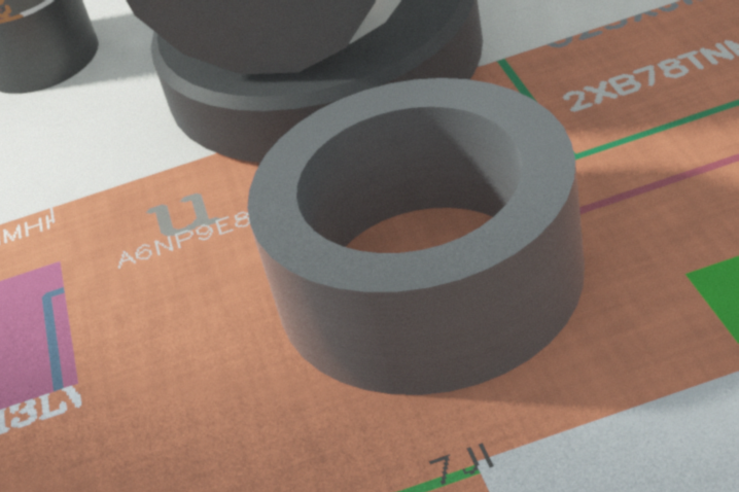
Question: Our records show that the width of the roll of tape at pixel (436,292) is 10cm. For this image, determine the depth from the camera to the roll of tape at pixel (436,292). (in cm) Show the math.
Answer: Actual size: about 10.0 cm (as stated)
Edges: (263, 262), (580, 212)
Apparent size = sqrt((580 - 263)^2 + (262 - 212)^2) = 321 px
Focal length: about 1230 px
Depth = focal length * actual size / apparent size = 1230 * 10.0 / 321 = 38.3 cm
